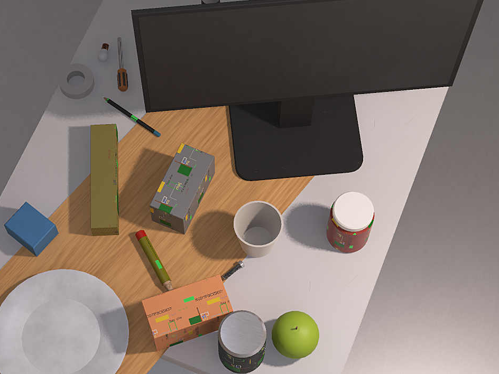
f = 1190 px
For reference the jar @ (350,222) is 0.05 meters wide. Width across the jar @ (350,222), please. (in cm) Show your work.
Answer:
Actual size ~ 5.0 cm, as given
There's nothing to calculate: the width is 5.0 cm.
